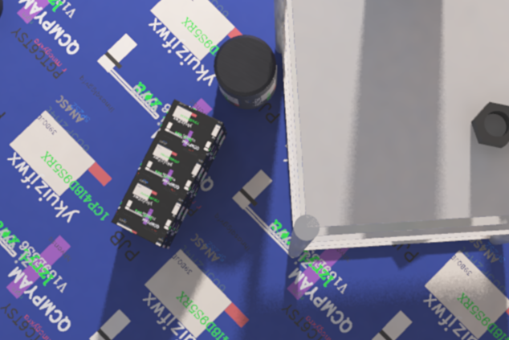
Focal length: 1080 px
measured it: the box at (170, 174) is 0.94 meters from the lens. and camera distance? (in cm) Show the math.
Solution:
Depth ≈ 94.0 cm, as given
Answer: 94.0 cm
